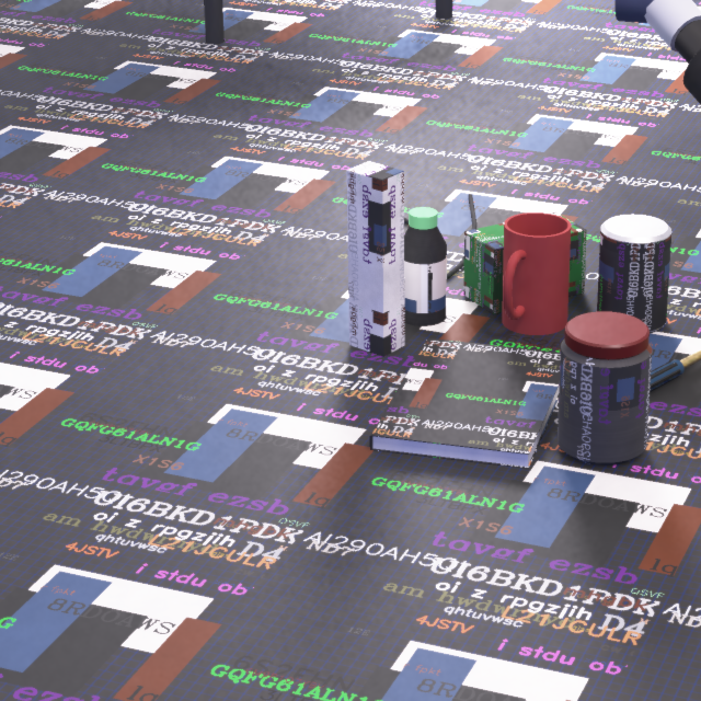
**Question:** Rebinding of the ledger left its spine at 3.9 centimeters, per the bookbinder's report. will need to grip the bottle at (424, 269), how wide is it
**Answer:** 4 centimeters

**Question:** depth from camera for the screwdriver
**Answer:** 196 centimeters

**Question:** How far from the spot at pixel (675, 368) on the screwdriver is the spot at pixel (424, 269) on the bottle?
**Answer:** 29 centimeters

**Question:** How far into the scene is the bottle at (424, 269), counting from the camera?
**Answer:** 205 centimeters

